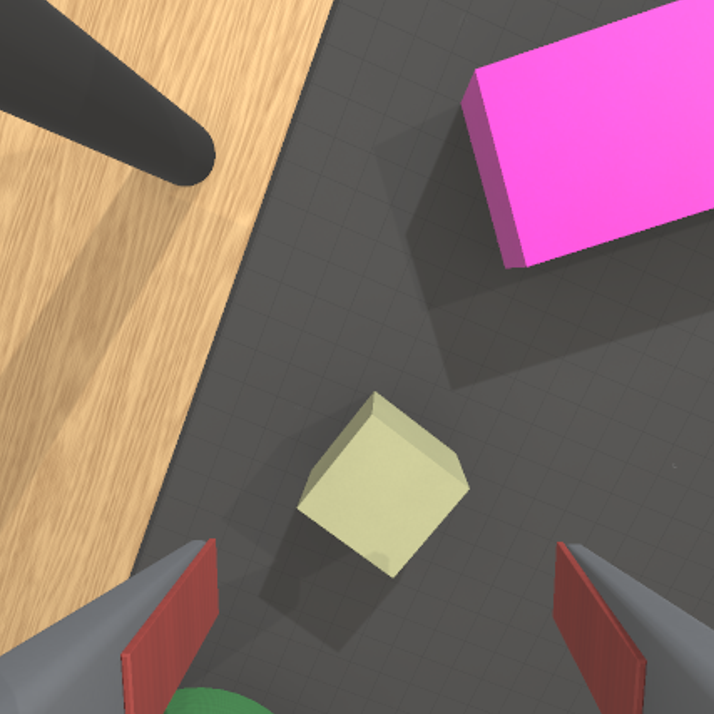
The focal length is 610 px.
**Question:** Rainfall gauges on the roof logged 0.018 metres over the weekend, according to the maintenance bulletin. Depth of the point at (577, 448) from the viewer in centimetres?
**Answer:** About 17.6 centimetres from the camera.

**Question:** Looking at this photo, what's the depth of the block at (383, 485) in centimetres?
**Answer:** The camera is 14.9 centimetres from the block at (383, 485).

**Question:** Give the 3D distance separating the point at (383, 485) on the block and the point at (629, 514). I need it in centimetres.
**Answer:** Around 8.3 centimetres, point to point.

